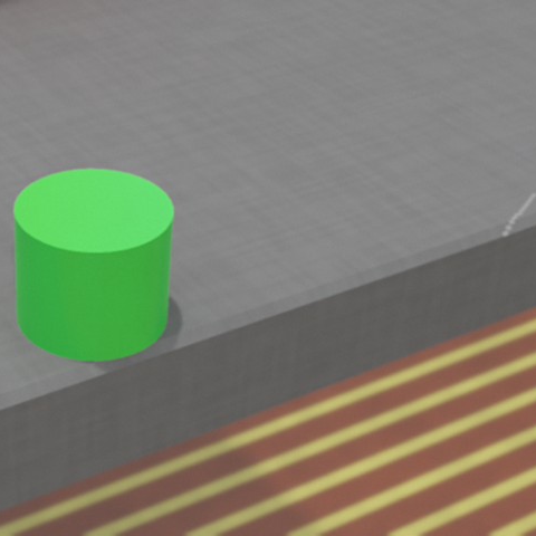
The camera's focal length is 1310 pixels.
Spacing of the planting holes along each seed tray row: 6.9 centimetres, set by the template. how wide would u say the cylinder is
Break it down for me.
Distance ≈ 25.5 cm
Edge pixels: (16, 265), (169, 265)
Size in pixels = 169 - 16 = 153 px
Physical size = distance * size in pixels / focal length = 25.5 * 153 / 1310 = 3.0 cm
